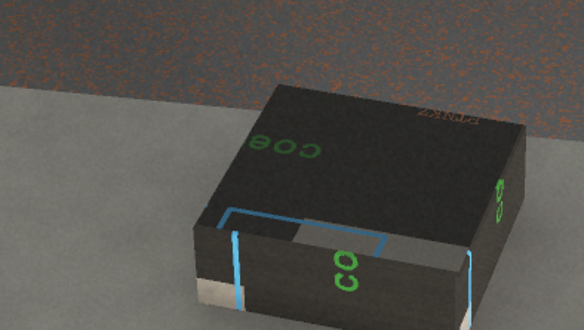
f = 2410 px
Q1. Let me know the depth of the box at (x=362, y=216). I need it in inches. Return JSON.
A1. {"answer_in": 26.3}

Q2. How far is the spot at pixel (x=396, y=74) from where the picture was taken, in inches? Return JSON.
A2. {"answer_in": 74.3}

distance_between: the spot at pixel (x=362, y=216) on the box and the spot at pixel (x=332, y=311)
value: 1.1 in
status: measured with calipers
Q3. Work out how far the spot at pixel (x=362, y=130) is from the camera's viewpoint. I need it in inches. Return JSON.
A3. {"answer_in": 27.9}

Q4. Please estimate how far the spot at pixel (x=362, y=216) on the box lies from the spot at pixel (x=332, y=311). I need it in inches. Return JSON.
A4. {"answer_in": 1.1}

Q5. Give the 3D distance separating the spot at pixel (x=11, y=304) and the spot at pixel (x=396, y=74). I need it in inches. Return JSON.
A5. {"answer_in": 48.5}

